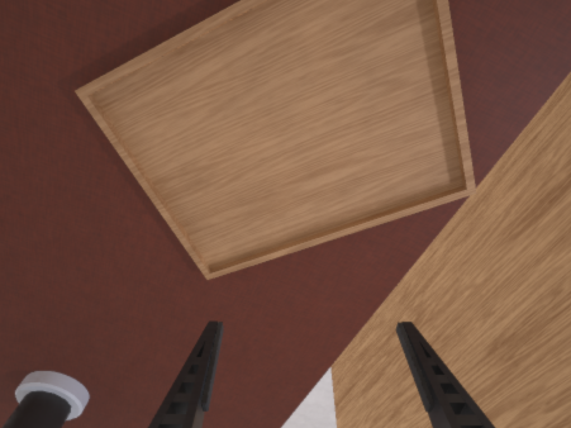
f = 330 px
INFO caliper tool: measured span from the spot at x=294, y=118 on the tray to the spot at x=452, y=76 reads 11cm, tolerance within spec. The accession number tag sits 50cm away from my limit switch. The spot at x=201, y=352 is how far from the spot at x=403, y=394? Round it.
~79cm.
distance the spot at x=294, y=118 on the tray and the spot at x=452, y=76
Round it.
11cm.
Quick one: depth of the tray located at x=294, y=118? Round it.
~25cm.
